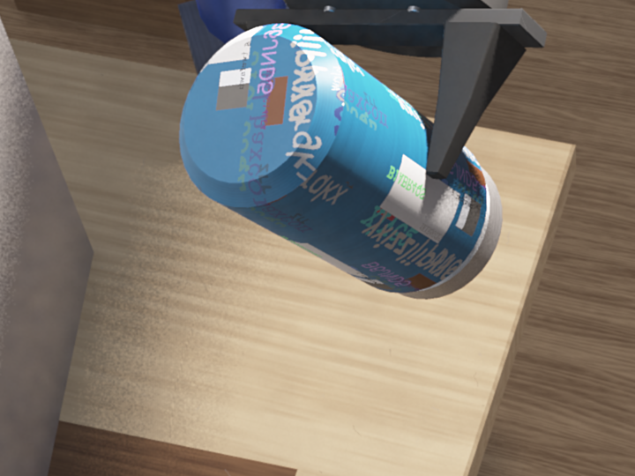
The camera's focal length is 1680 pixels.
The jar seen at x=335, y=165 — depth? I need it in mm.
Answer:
514 millimetres
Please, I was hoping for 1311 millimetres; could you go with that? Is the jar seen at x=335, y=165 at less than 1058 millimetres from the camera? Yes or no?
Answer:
yes
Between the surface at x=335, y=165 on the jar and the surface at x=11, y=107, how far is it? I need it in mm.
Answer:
401 millimetres
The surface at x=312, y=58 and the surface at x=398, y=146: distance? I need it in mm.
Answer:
45 millimetres
